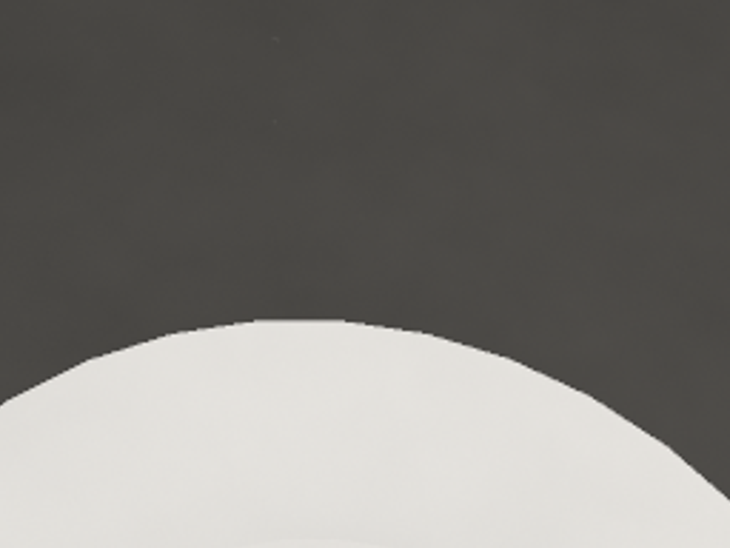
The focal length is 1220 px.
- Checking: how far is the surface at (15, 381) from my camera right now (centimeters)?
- 28 centimetres
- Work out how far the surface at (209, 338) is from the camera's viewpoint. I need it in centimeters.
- 27 centimetres
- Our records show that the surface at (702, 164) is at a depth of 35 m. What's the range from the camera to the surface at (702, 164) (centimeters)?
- I think there's been a mix-up: it looks like 35 centimetres, not 35 m.
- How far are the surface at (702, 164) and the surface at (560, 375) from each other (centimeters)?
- 8 centimetres
